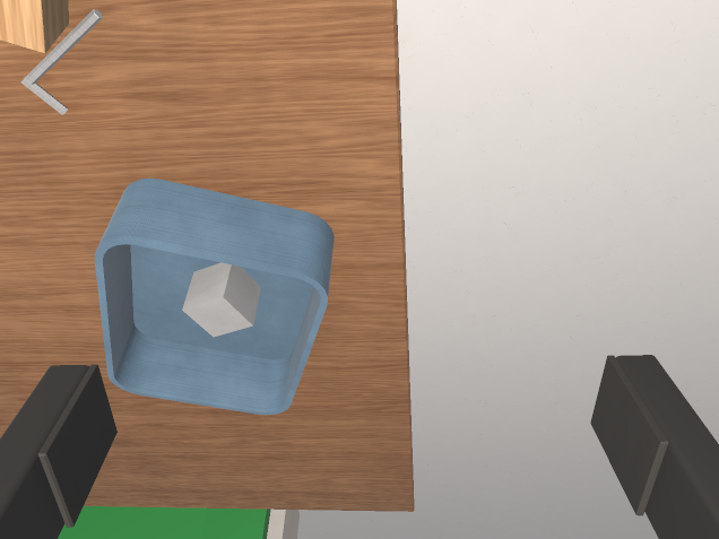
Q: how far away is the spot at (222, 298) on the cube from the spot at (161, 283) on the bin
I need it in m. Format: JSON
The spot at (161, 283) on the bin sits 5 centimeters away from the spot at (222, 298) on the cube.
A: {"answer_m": 0.05}
